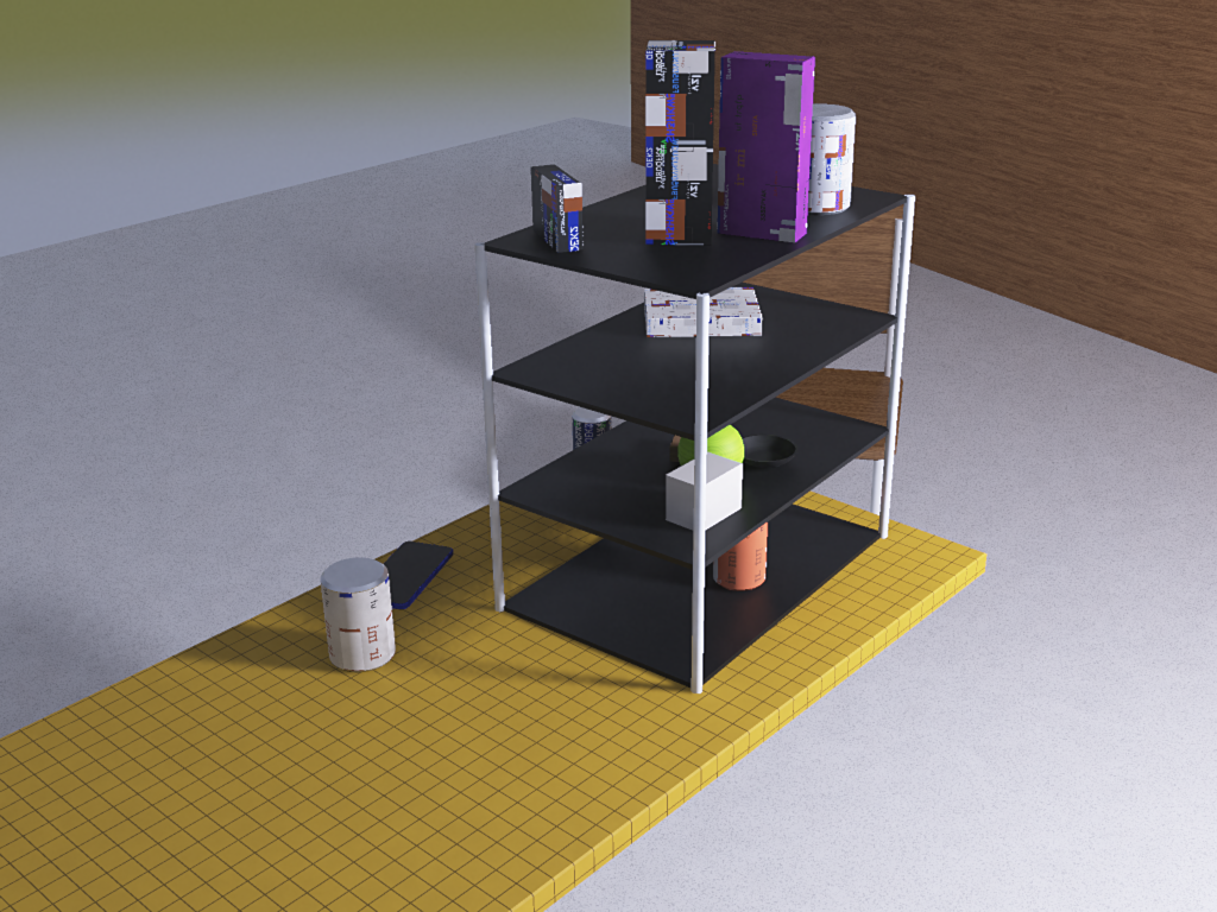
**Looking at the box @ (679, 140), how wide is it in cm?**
approx. 7cm

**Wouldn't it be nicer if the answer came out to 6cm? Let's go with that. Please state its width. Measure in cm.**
approx. 7cm

